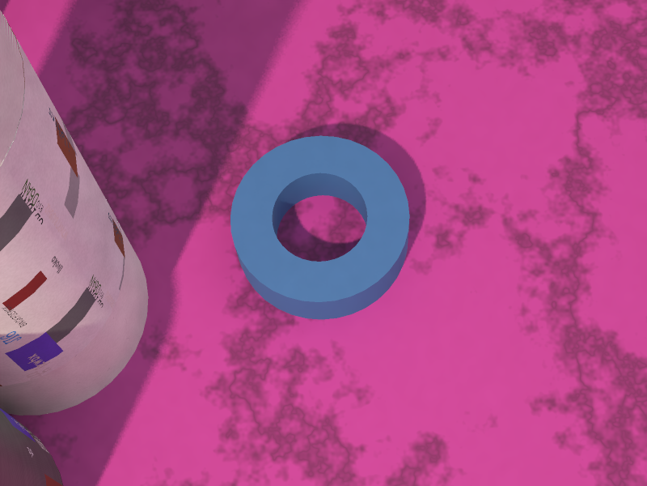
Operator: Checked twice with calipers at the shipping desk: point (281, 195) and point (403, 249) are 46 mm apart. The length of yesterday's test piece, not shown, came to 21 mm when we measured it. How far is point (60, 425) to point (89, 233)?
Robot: 95 mm.
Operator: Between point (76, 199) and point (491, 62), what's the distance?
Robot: 186 mm.
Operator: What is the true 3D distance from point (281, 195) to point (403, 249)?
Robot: 46 mm.
